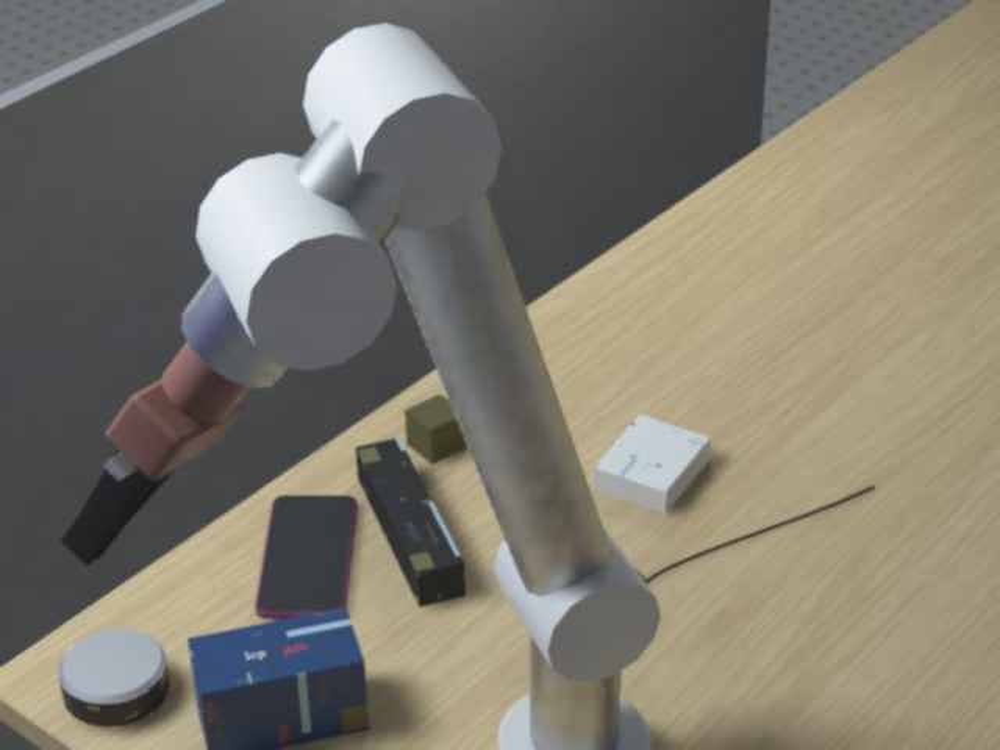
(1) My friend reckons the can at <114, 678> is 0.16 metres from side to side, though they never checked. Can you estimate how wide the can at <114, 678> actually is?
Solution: 0.08 metres.
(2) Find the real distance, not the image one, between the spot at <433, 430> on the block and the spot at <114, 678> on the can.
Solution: 0.39 metres.
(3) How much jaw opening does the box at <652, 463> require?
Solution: 0.08 metres.
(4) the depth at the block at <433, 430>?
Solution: 1.91 metres.
